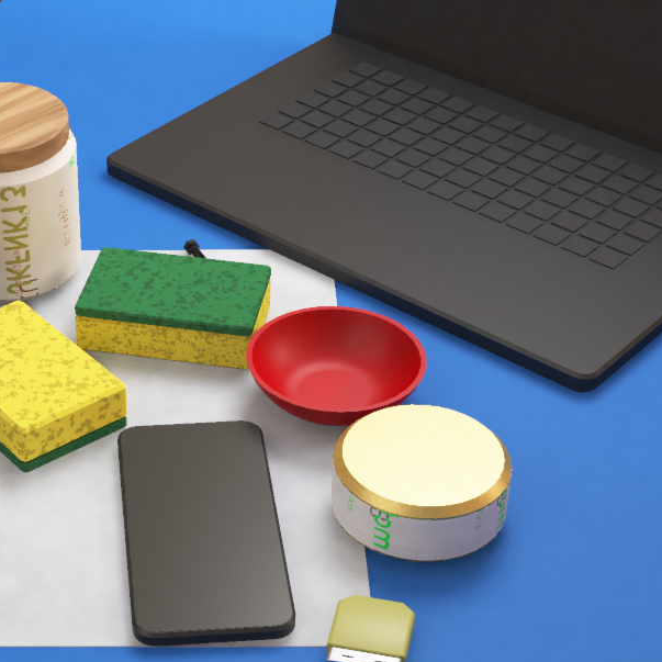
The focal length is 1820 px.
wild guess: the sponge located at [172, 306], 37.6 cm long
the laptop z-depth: 113 cm
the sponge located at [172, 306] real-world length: 10.1 cm
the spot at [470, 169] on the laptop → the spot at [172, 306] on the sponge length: 25.2 cm
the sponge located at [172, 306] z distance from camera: 98.4 cm
